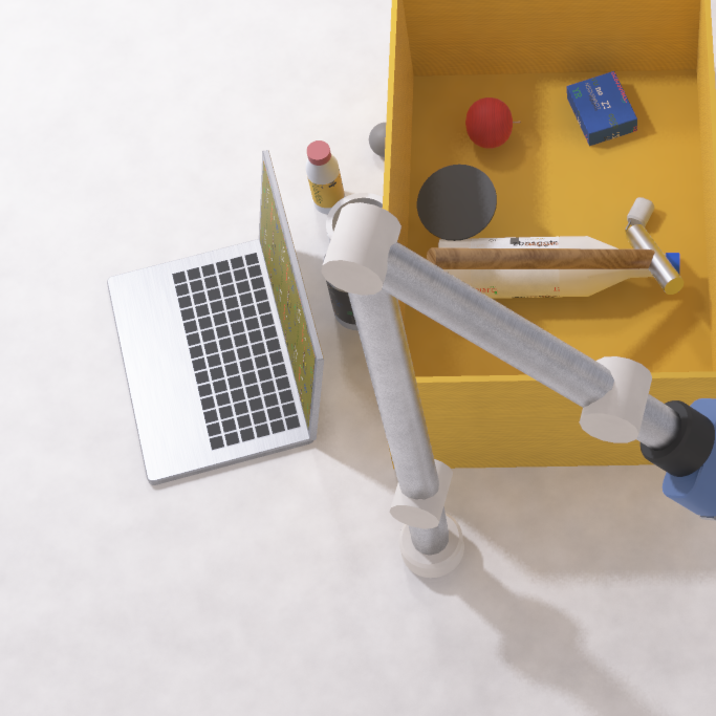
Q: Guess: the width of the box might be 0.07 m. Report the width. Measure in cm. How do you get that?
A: Distance ~ 263.8 cm
Opposite edges: (578, 119), (626, 96)
Span in the image = sqrt((626 - 578)**2 + (119 - 96)**2) = 53 px
Focal length ~ 1990 px
True span = distance * span in the image / focal length = 263.8 * 53 / 1990 = 7.0 cm
